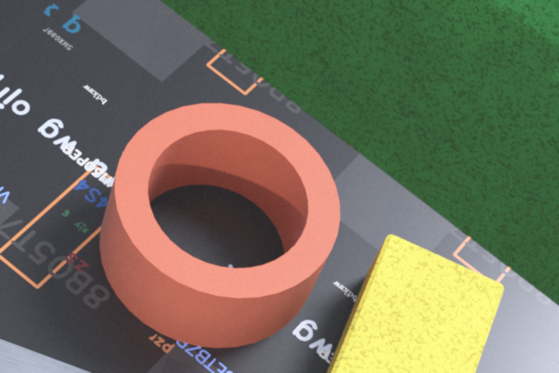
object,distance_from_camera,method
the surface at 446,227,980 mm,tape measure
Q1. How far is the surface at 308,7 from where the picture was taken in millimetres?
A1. About 1337 mm.

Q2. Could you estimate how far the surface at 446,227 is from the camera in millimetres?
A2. 980 mm.

